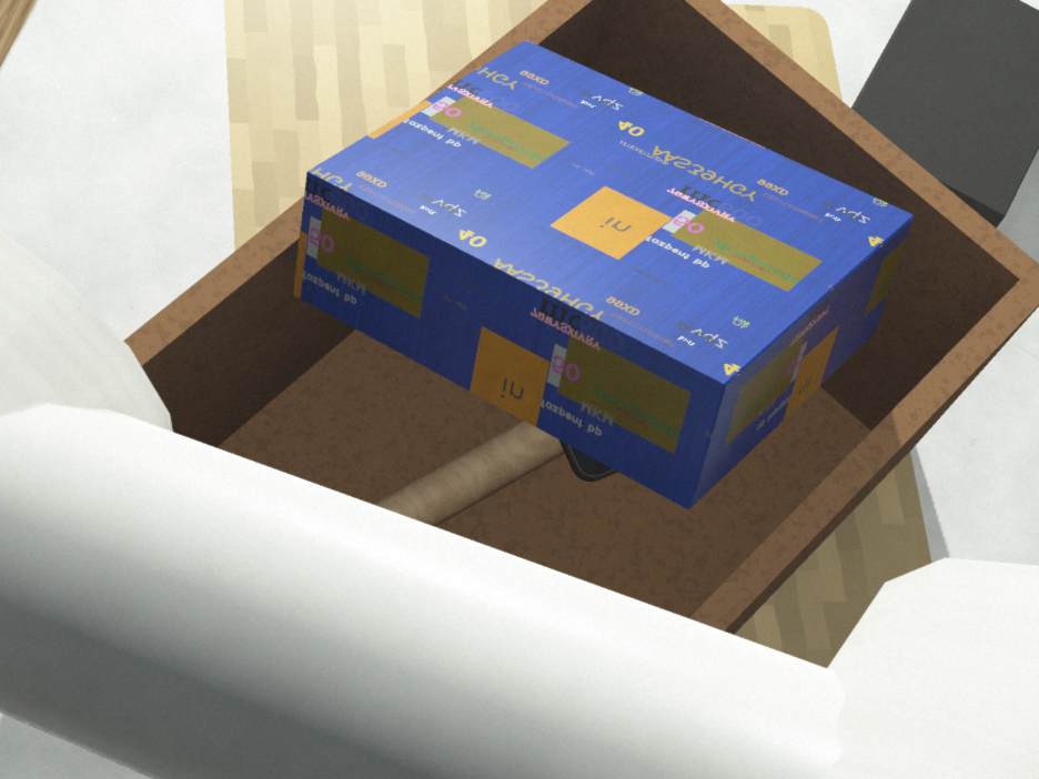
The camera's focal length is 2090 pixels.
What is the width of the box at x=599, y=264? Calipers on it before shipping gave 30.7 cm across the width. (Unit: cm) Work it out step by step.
Real size ~ 30.7 cm, as given
There's nothing to calculate: the width is 30.7 cm.
